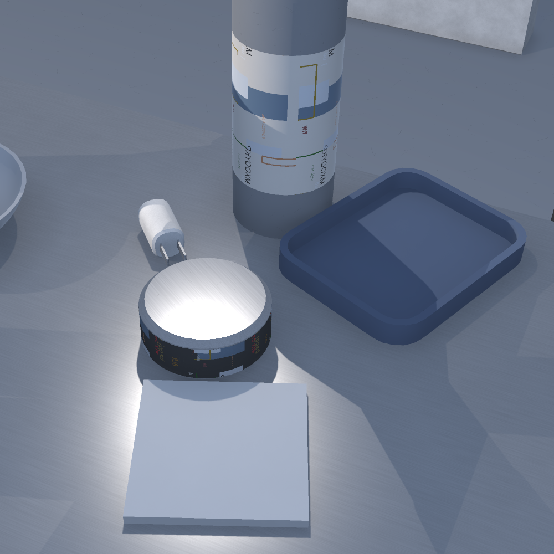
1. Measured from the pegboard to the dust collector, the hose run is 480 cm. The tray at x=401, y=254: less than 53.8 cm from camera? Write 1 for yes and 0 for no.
0
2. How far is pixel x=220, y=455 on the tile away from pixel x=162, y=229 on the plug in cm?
Just about 19.1 cm.
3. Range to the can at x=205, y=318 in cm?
I'd estimate 61.4 cm.
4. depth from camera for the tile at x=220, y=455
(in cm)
The camera is 57 cm from the tile at x=220, y=455.
